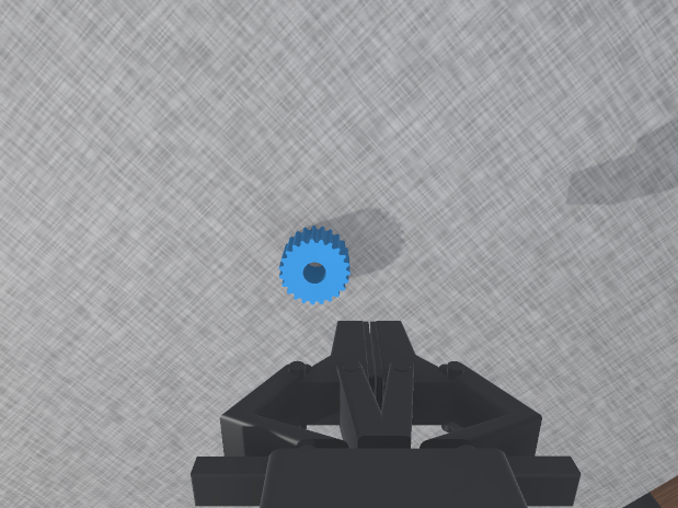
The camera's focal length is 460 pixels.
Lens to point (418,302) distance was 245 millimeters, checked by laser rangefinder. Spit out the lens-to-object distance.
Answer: 245 millimeters.
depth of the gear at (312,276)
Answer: ~225 millimeters.
